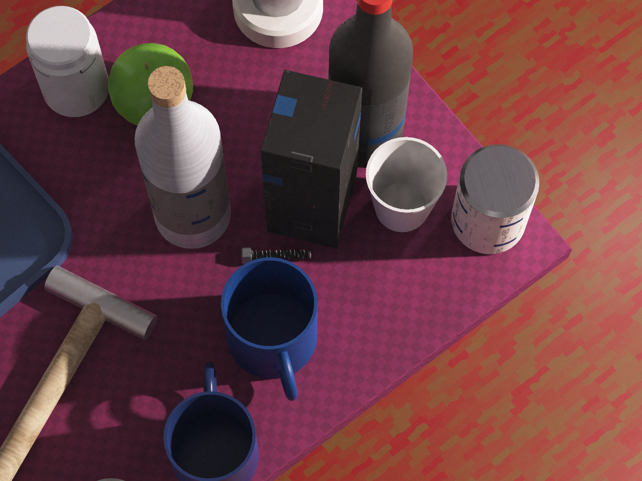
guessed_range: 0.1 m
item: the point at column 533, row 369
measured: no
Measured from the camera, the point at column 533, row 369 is 2.5 m away.
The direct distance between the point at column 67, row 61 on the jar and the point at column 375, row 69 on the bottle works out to 0.3 m.
